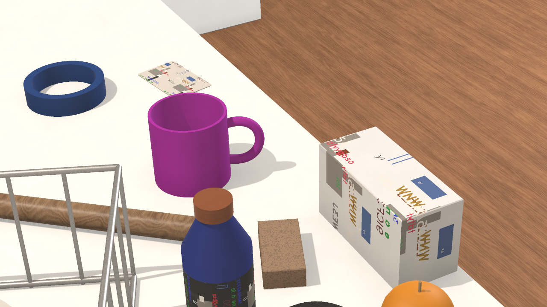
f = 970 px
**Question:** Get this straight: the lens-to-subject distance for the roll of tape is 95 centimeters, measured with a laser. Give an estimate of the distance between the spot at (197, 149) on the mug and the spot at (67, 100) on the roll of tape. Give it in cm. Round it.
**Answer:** 20 centimeters

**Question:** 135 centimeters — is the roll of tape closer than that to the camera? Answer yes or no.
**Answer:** yes

